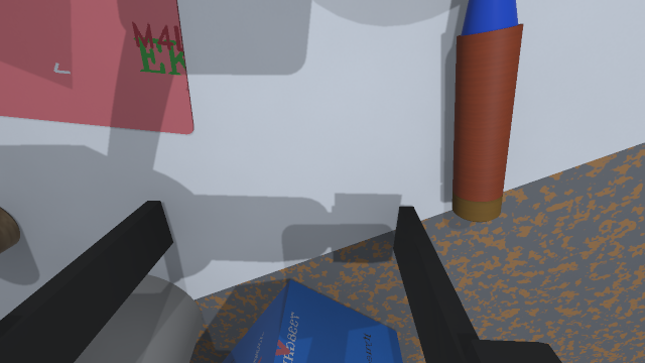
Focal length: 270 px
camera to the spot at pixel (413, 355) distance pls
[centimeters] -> Around 16.7 cm
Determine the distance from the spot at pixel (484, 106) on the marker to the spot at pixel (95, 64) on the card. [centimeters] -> Around 13.4 cm
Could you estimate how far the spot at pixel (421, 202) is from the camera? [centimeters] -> Around 11.7 cm
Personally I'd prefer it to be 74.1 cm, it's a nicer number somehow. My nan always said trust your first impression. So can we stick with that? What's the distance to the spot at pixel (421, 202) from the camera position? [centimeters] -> Around 11.7 cm
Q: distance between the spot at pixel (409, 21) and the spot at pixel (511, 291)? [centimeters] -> Around 13.9 cm
